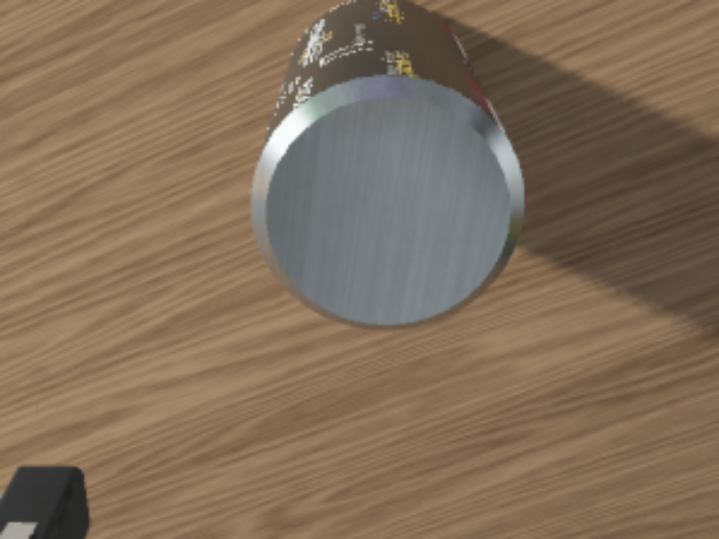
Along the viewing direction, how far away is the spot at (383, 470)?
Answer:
Maybe 0.396 meters.
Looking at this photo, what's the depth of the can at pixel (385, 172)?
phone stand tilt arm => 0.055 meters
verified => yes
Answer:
I'd say 0.208 meters.
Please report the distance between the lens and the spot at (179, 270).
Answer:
Roughly 0.354 meters from the viewpoint.
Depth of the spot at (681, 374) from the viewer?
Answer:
Roughly 0.374 meters from the viewpoint.
